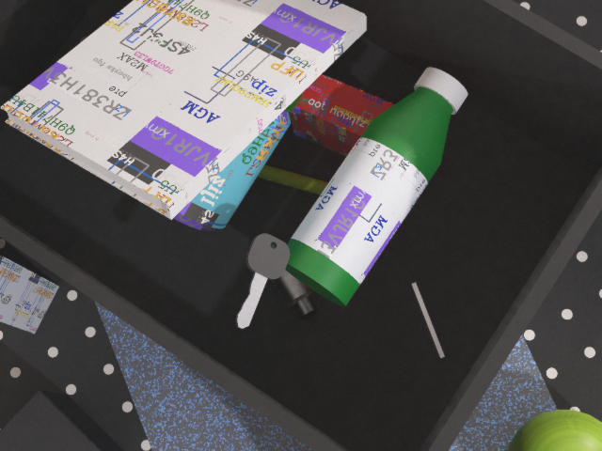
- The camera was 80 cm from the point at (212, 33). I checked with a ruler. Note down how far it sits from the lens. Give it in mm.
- 800 millimetres
